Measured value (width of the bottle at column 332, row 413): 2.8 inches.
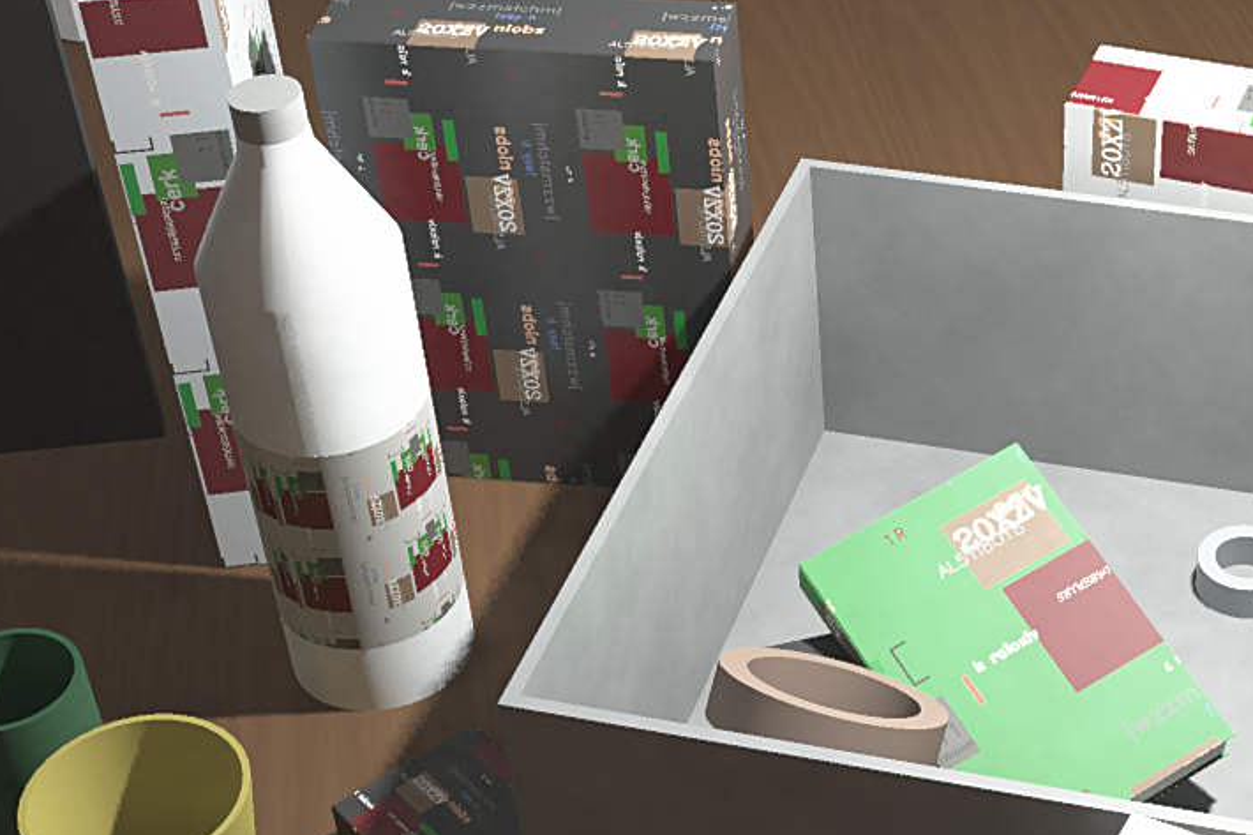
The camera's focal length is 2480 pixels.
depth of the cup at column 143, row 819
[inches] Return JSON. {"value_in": 34.7}
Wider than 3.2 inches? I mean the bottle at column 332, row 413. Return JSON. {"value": false}
